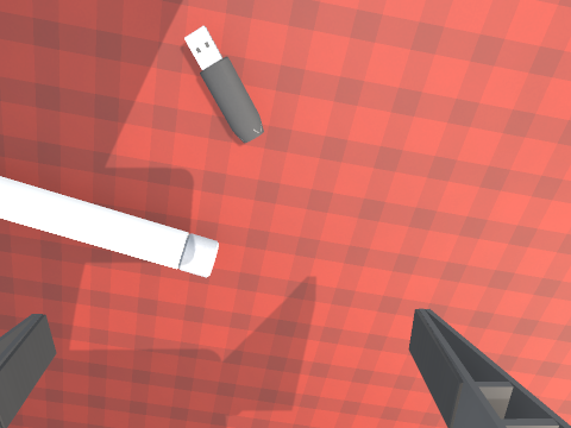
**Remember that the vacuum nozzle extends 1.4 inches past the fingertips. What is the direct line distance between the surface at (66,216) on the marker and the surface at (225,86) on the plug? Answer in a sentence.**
I get 3.1 inches.

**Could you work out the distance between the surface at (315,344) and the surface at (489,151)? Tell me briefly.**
Straight line: 4.6 inches.

